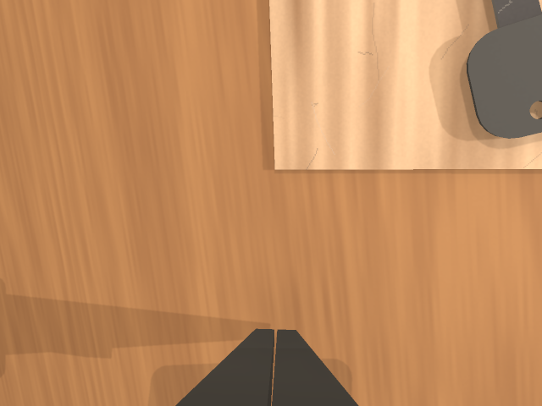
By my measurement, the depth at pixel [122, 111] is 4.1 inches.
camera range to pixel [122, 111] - 4.1 inches.
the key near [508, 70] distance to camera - 3 inches.
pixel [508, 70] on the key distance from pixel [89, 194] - 3.7 inches.
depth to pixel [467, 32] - 3.1 inches.
